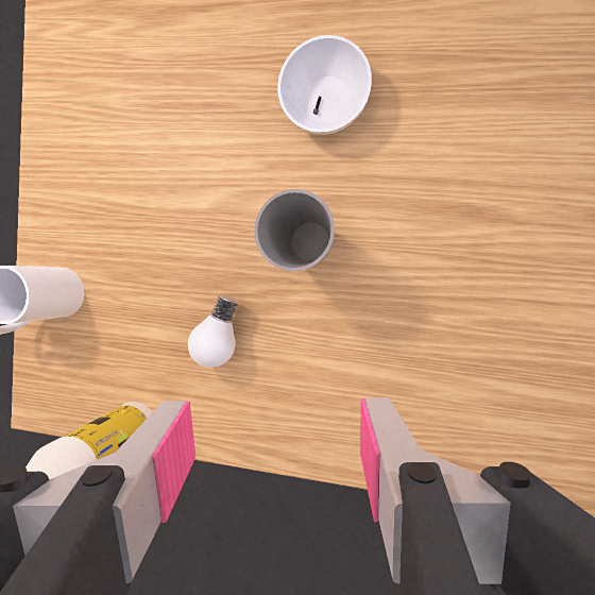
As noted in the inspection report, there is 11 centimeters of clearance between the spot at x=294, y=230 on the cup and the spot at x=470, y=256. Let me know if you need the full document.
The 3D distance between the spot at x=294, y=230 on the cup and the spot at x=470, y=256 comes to 11 centimeters.
